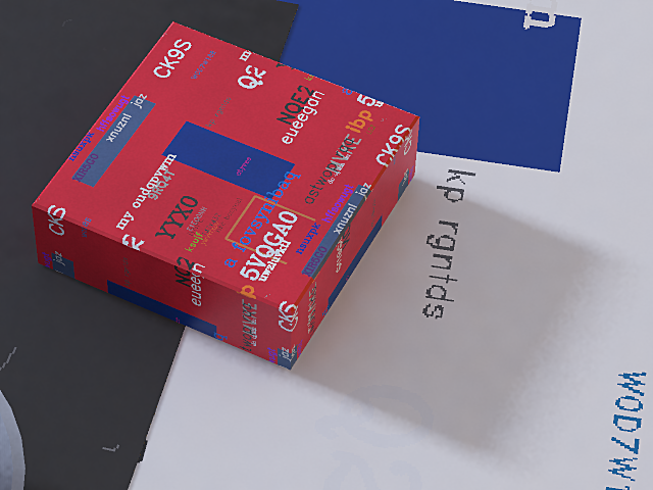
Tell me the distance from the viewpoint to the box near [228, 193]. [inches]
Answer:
25.5 in
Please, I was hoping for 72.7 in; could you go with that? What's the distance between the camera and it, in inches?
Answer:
25.5 in
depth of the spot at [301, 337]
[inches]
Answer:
25.2 in
